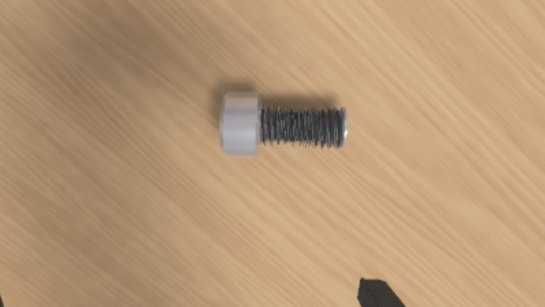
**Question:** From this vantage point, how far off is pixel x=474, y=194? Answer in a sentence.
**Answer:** The camera is separated from pixel x=474, y=194 by 21.6 cm.

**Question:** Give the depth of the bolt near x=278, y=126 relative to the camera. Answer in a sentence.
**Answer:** The camera sees the bolt near x=278, y=126 at a depth of 18.1 cm.

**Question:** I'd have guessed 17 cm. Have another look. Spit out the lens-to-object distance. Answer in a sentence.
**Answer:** The bolt near x=278, y=126 is at a depth of 18.1 cm.

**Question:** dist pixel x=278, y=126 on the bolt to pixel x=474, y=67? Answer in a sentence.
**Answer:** The segment joining pixel x=278, y=126 on the bolt and pixel x=474, y=67 has a length of 8.9 cm.

